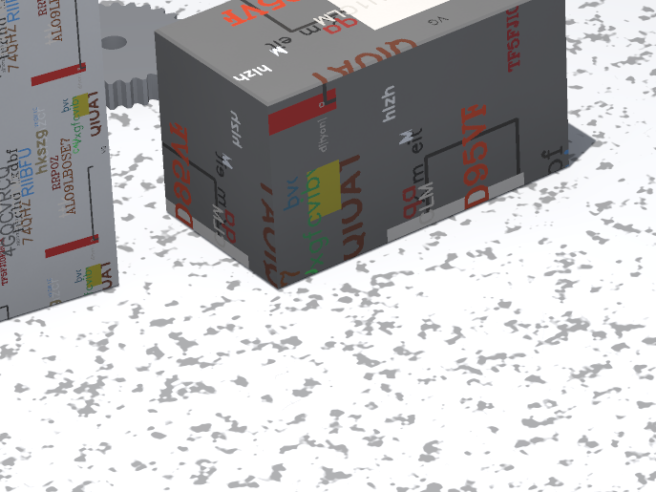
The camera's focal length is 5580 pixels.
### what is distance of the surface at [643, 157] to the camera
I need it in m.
around 1.81 m

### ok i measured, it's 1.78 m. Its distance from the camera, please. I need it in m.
1.78 m

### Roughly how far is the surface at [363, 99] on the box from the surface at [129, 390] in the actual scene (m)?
around 0.12 m

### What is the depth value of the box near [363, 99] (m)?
around 1.71 m

